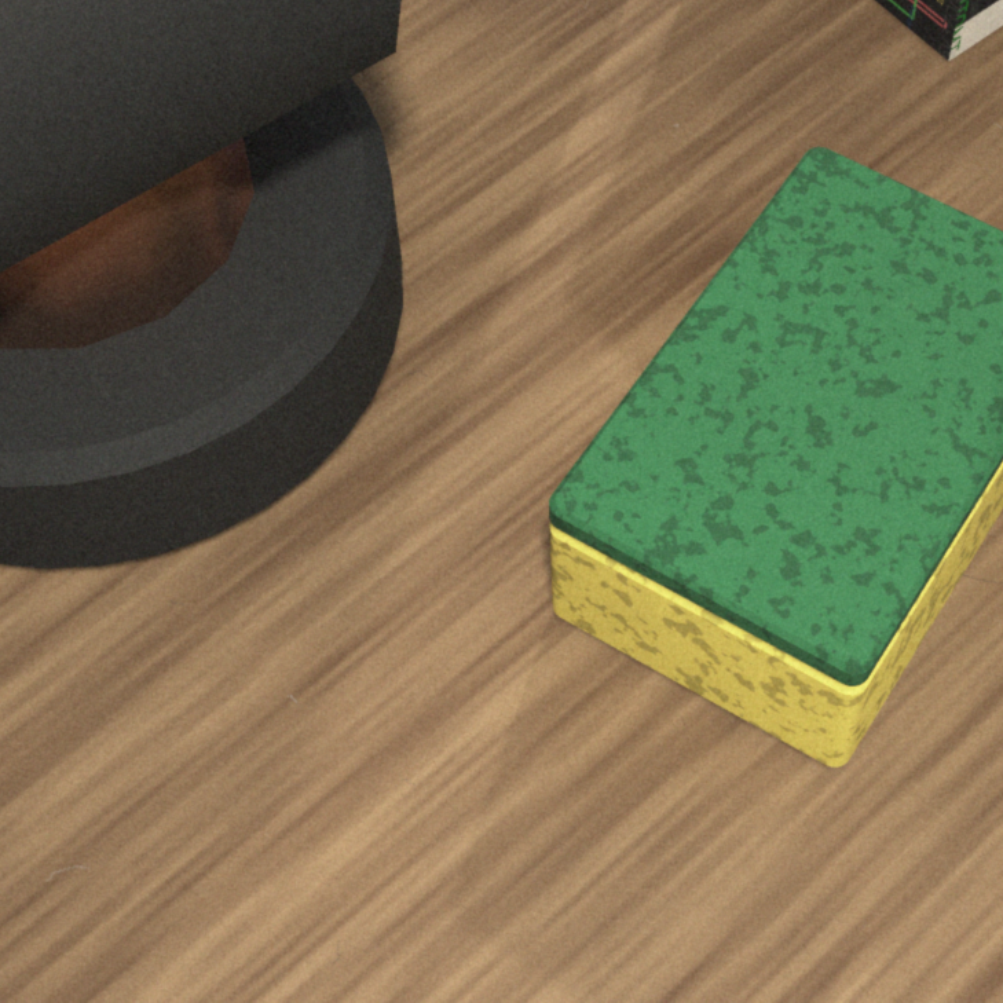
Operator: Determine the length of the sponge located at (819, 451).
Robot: 9.5 centimeters
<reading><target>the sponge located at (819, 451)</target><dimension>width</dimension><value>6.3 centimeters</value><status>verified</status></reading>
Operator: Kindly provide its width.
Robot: 6.3 centimeters
